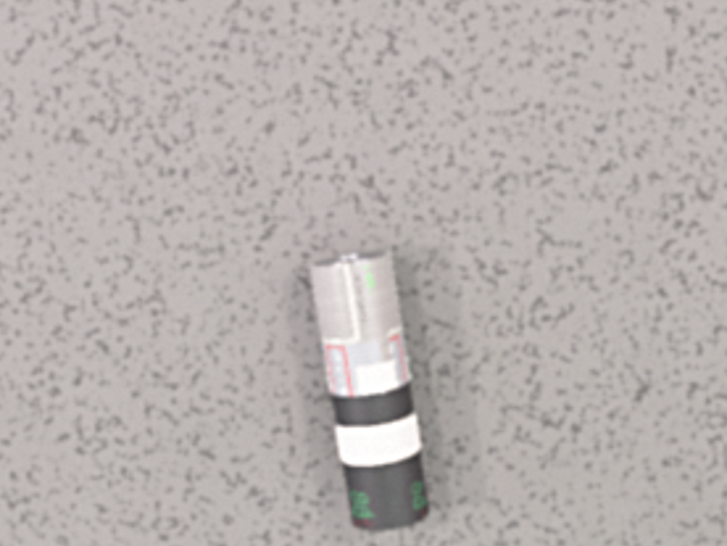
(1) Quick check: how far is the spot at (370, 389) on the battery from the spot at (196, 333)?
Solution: Around 5.2cm
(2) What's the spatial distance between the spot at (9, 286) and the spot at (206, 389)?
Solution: Around 5.9cm
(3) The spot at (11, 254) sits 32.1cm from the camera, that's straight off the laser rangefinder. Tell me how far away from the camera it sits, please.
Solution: 32.1cm
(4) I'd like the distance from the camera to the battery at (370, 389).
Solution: Around 30.5cm
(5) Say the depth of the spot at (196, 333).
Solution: Around 32.4cm
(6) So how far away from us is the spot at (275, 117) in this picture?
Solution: Around 31.7cm
